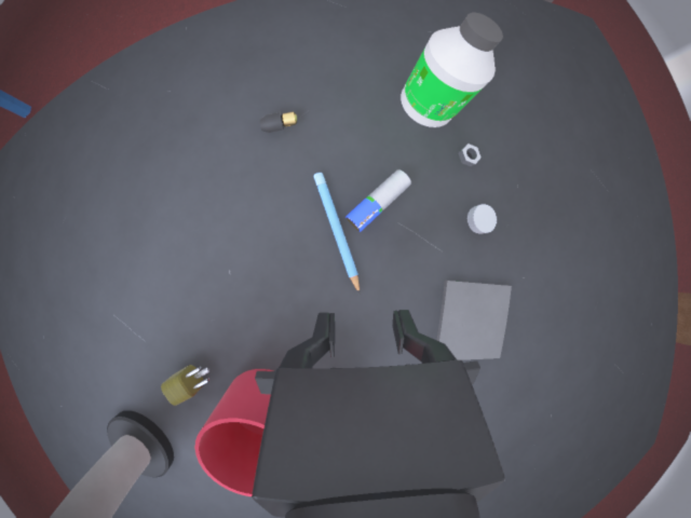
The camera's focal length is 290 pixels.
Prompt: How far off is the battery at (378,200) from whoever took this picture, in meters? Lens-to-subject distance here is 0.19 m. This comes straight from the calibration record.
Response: 0.19

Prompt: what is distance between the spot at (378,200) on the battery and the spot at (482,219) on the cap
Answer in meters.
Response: 0.084

